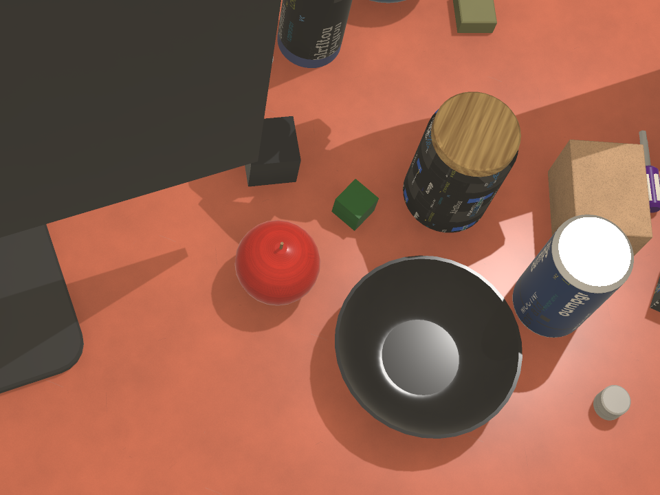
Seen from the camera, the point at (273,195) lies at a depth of 1008 mm.
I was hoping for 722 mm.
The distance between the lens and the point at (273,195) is 1008 mm.
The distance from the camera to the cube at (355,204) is 984 mm.
